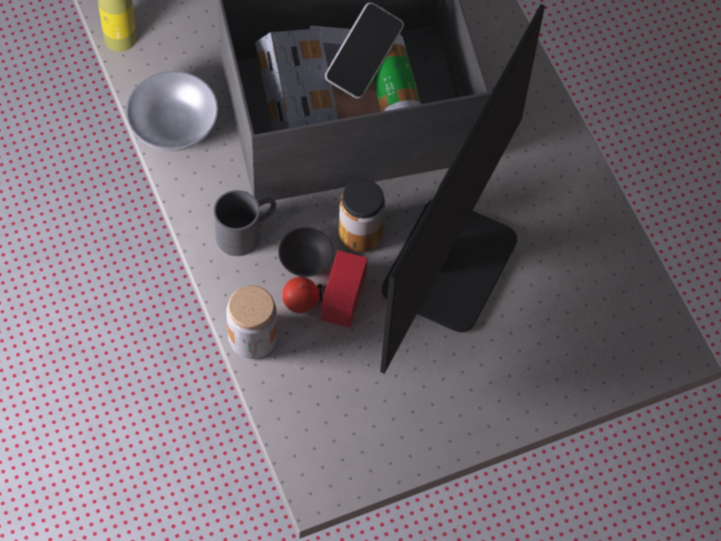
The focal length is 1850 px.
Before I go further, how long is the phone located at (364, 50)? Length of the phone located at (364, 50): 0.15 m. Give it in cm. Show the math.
Physical size = 15.0 cm (as stated)
So the length is 15.0 cm.
